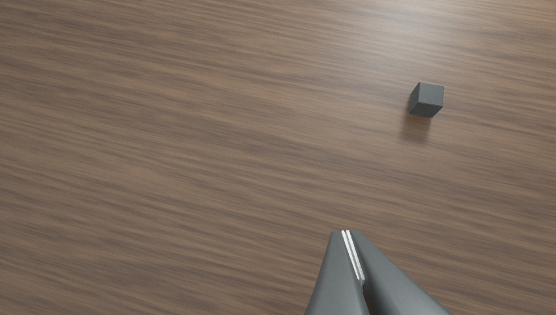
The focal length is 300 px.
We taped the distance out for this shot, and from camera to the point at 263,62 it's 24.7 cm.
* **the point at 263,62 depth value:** 24.7 cm
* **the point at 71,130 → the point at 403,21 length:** 28.9 cm
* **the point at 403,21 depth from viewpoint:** 25.6 cm
